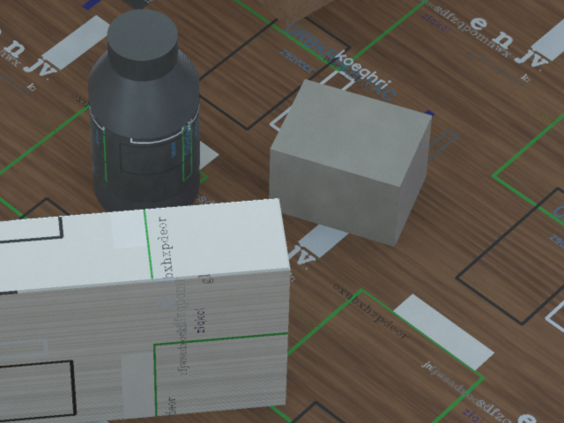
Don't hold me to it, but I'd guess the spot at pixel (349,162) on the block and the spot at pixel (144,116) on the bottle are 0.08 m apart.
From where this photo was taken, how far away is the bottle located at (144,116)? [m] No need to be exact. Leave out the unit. 1.15
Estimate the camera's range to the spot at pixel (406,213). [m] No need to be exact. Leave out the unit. 1.2
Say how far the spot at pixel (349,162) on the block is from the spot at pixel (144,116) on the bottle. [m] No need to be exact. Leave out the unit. 0.09
